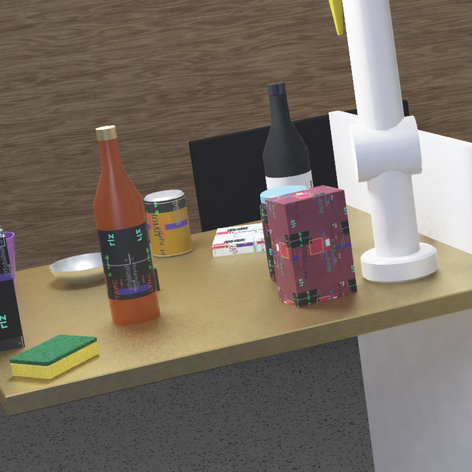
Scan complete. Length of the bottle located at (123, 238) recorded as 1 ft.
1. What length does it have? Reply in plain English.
No need to estimate: it's 1 ft.
